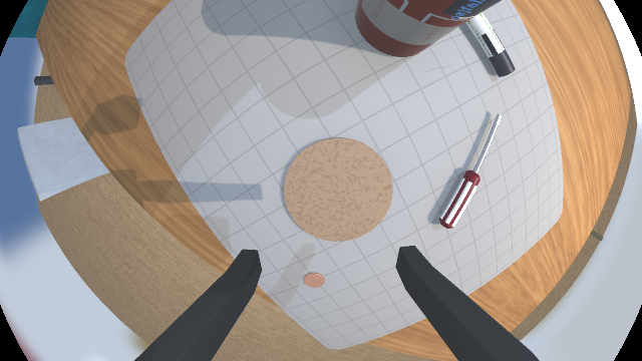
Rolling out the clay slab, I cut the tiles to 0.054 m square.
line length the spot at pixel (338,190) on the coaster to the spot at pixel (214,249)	0.152 m
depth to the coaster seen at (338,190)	0.175 m
